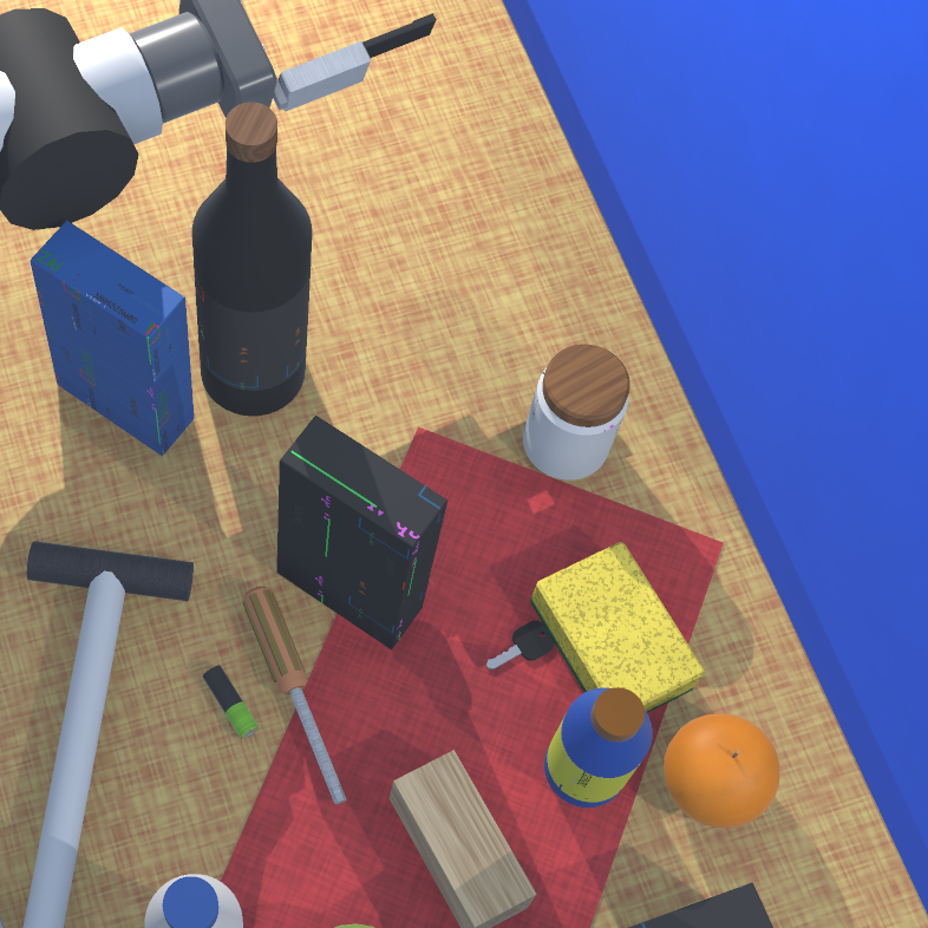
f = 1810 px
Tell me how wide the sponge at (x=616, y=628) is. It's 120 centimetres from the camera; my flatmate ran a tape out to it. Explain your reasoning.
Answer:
Depth: about 120.0 cm, as given
Edges: (567, 664), (662, 607)
Apparent size = sqrt((662 - 567)^2 + (664 - 607)^2) = 111 px
True size = depth * apparent size / focal length = 120.0 * 111 / 1810 = 7.4 cm
